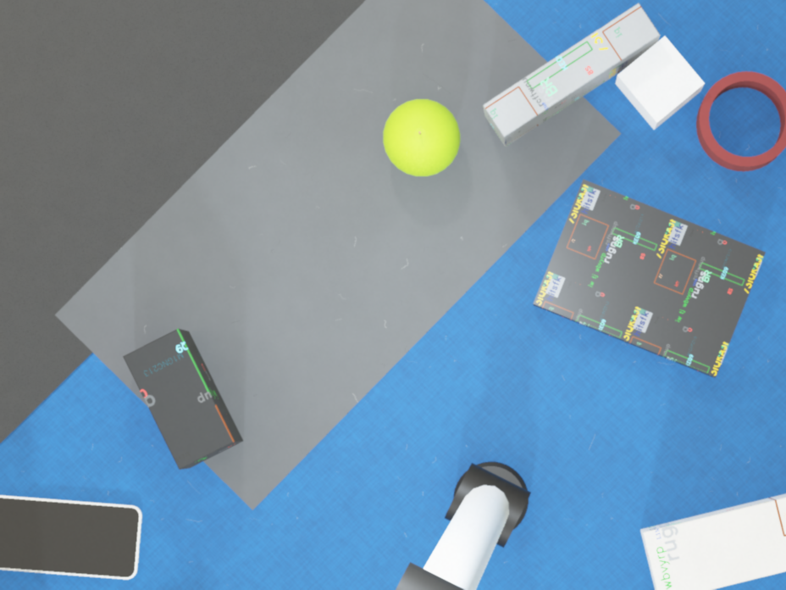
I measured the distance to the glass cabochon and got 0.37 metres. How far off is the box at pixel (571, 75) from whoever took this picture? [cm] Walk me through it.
Actual size ~ 18.7 cm
Endpoints: (492, 127), (651, 22)
Size in the image = sqrt((651 - 492)**2 + (127 - 22)**2) = 191 px
Focal length ~ 2430 px
Depth = focal length * actual size / size in the image = 2430 * 18.7 / 191 = 237.9 cm
